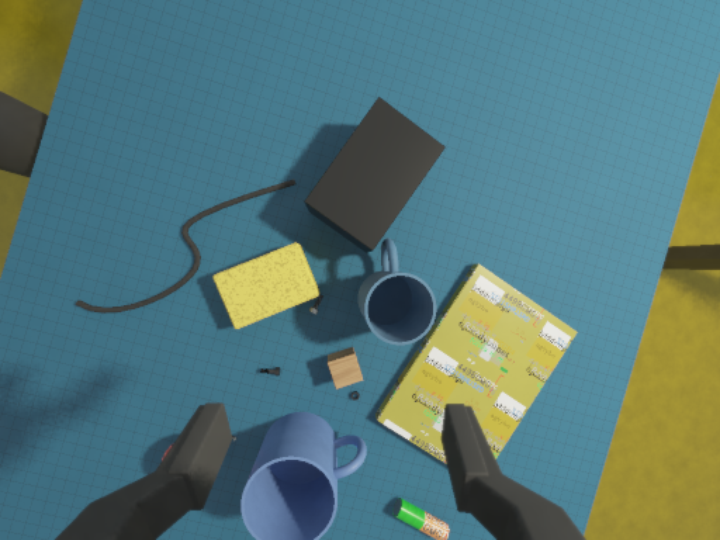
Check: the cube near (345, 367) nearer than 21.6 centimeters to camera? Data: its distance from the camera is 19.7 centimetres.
yes

